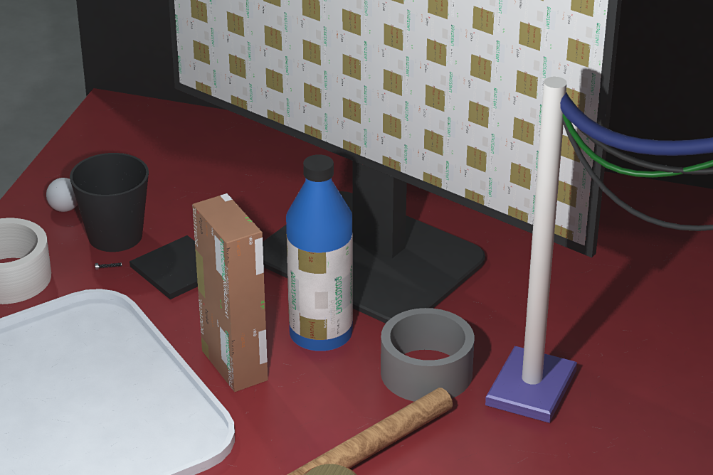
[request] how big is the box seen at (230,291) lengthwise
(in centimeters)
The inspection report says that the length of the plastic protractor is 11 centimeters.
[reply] ~20 centimeters
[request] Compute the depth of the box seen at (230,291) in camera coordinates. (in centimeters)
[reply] ~172 centimeters
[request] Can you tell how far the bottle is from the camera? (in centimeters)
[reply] ~178 centimeters
